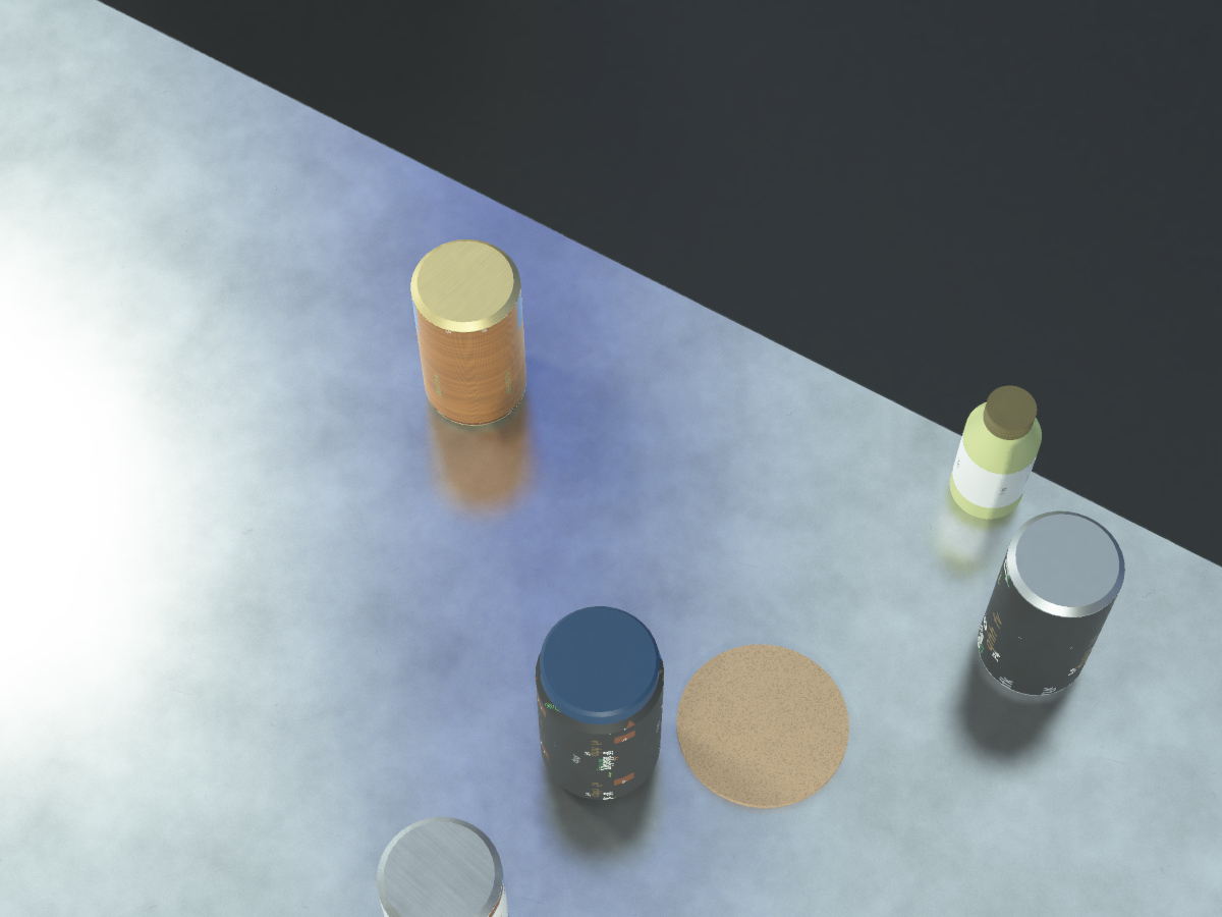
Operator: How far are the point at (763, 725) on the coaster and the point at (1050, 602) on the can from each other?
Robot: That's roughly 195 mm.
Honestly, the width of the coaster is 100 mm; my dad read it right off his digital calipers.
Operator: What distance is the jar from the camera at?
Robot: The depth is 1169 mm.
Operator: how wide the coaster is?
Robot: 100 mm
